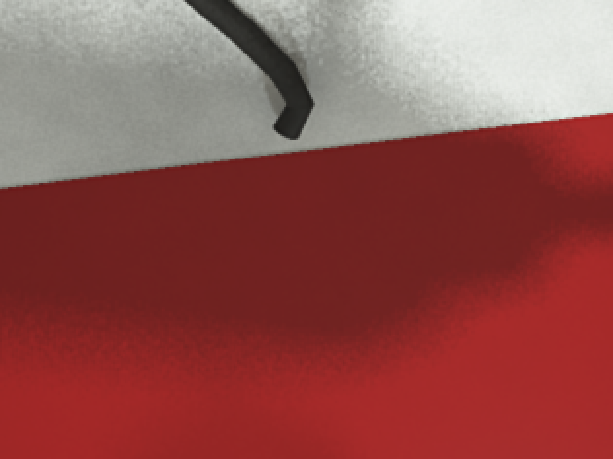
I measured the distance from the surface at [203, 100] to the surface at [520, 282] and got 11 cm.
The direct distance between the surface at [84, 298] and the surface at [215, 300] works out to 4 cm.
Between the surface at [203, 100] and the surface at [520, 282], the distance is 11 cm.
